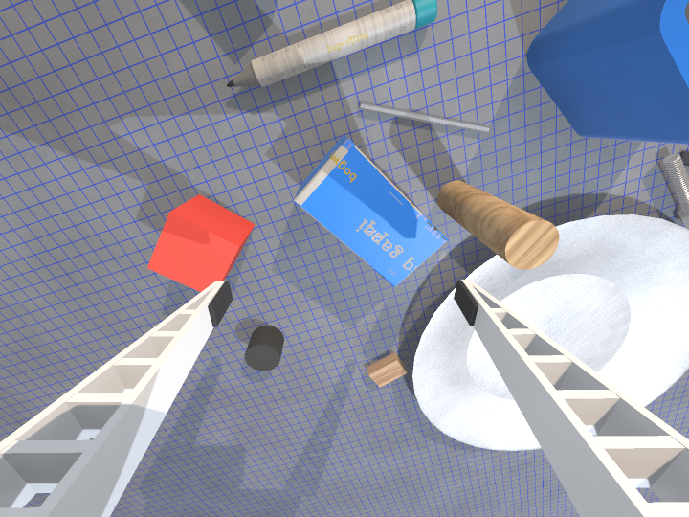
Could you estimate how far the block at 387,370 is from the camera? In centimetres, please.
Close to 24.3 centimeters.
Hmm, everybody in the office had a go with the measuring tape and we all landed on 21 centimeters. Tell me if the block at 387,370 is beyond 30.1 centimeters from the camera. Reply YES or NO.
NO.
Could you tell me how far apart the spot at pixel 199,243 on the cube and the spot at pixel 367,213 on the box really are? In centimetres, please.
I get 7.9 centimeters.
